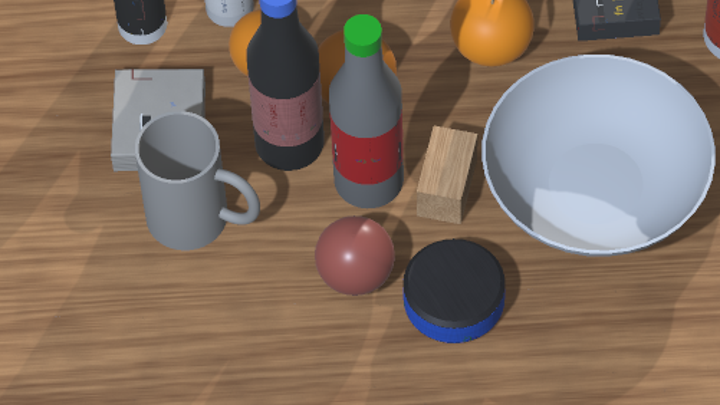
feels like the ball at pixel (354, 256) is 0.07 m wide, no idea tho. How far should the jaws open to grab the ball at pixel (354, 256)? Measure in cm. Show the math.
Distance from the camera ≈ 267.4 cm
Opposite edges: (315, 255), (394, 255)
Apparent span = 394 − 315 = 79 px
Focal length ≈ 3230 px
Physical span = distance from the camera × apparent span / focal length = 267.4 × 79 / 3230 = 6.5 cm
